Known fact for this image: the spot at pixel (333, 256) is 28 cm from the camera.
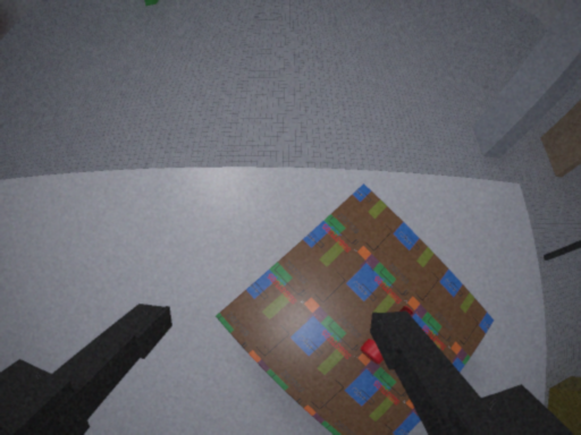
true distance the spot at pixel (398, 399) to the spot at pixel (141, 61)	288 cm
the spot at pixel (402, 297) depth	27 cm
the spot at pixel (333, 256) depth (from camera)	28 cm
